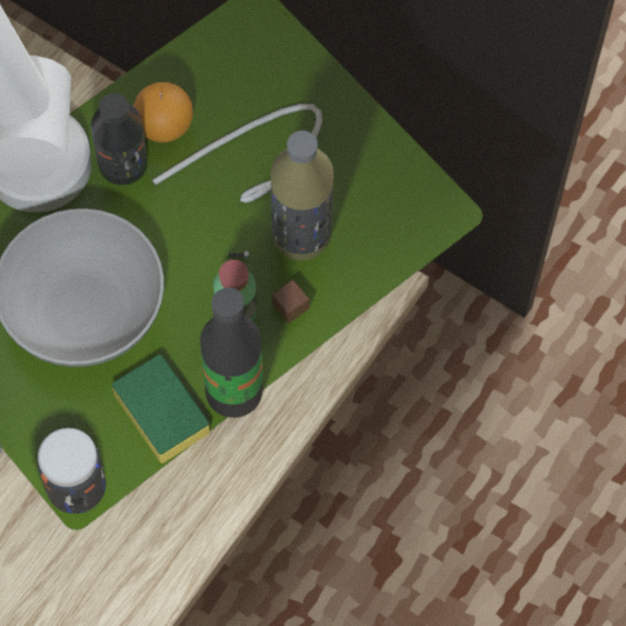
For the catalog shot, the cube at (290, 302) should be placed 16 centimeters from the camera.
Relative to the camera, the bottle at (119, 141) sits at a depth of 215 centimeters.
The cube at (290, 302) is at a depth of 214 centimeters.
